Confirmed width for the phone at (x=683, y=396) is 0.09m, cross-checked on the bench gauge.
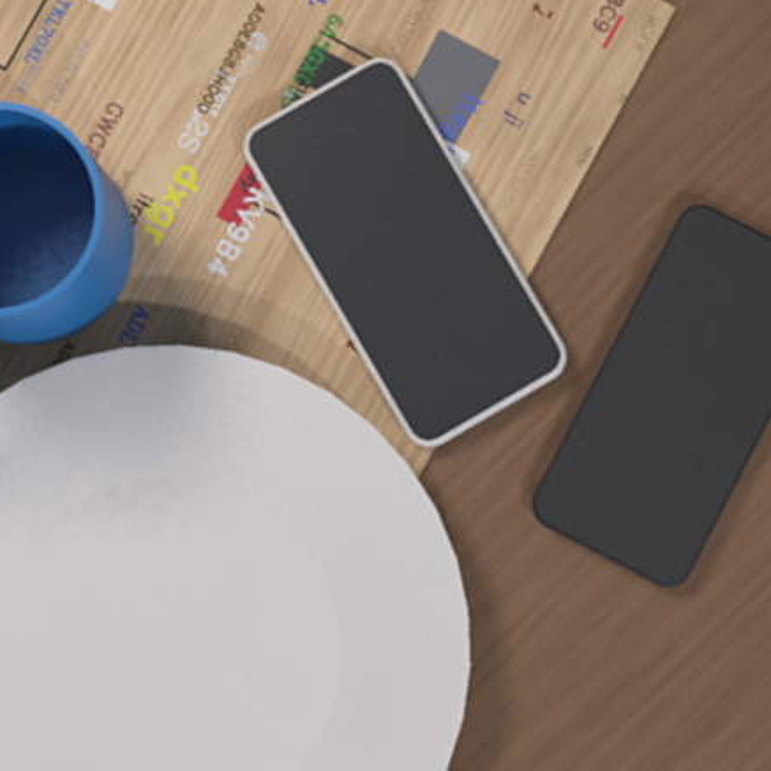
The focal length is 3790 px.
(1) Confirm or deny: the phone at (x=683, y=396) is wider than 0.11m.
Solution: no
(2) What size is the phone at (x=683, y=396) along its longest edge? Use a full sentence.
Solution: The longest visible dimension of the phone at (x=683, y=396) is 0.19m.
